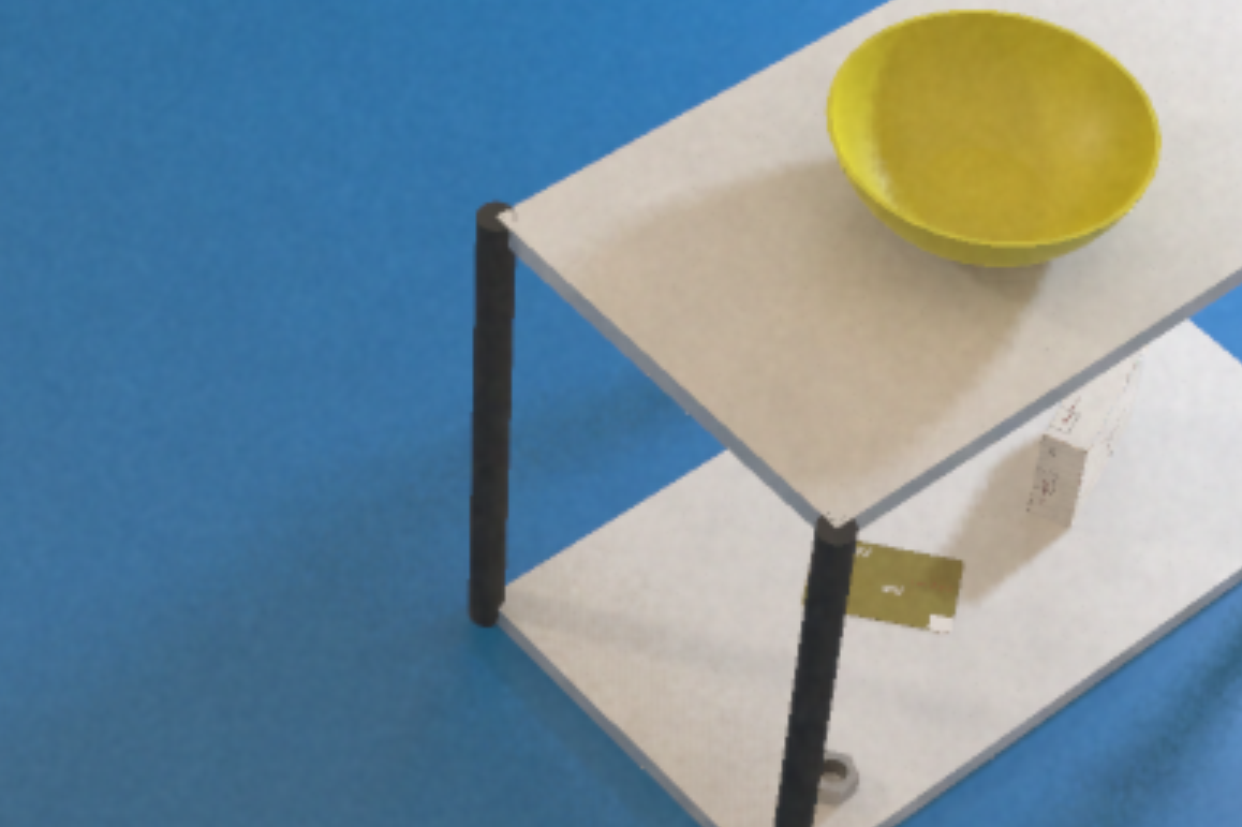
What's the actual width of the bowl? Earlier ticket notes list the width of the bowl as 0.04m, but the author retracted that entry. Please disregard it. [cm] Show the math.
Distance from the camera ~ 172.4 cm
Edge pixels: (831, 138), (1159, 138)
Span in the image = 1159 - 831 = 328 px
Focal length ~ 3490 px
Actual span = distance from the camera * span in the image / focal length = 172.4 * 328 / 3490 = 16.2 cm
